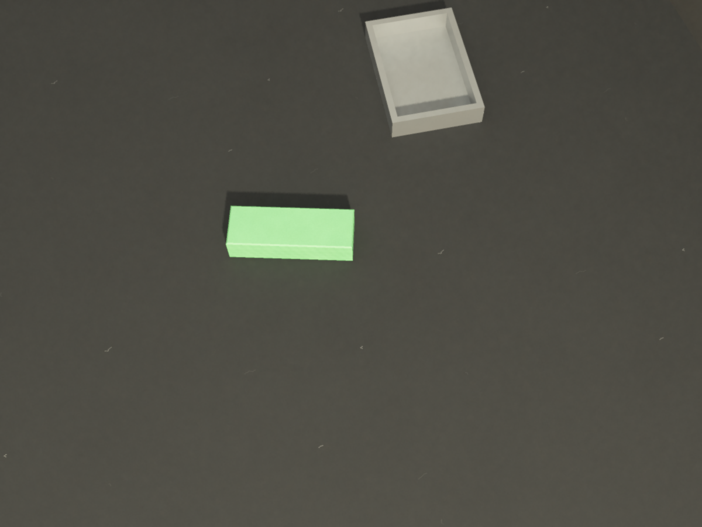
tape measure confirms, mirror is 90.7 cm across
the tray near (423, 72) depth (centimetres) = 62.9
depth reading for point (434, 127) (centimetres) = 60.7
